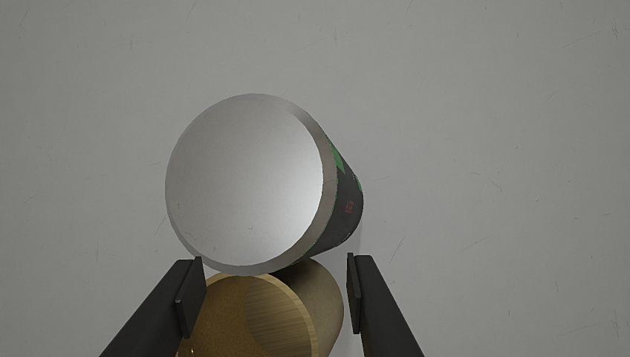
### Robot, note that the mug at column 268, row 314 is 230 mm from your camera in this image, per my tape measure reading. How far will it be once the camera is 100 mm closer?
It works out to 130 mm.

